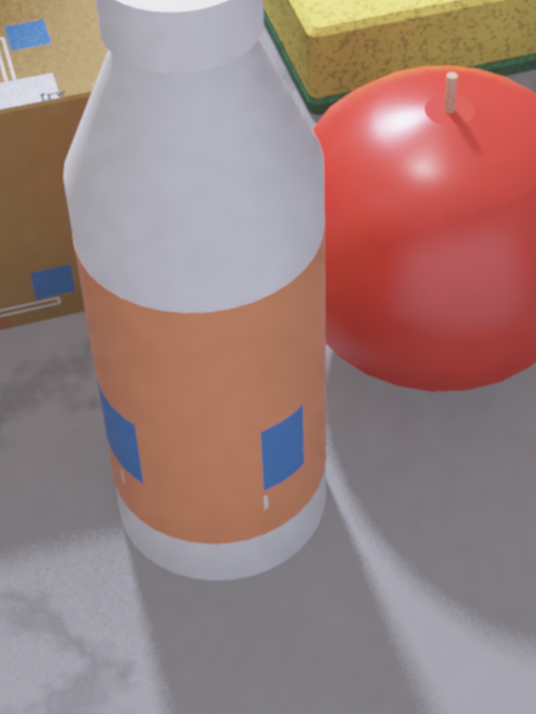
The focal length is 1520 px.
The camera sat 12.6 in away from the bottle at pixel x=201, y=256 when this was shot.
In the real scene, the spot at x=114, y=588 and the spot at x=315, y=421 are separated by 2.9 in, point to point.
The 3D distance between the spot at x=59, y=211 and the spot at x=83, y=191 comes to 4.7 in.
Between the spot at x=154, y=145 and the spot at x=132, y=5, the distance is 1.2 in.
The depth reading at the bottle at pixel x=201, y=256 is 12.6 in.
